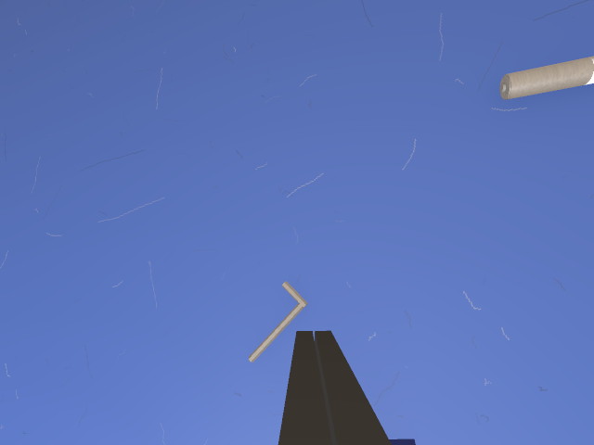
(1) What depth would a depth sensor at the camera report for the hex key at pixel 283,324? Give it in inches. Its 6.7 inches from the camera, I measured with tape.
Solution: That's 6.7 inches.
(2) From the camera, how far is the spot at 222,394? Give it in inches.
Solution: Depth: 6.9 inches.
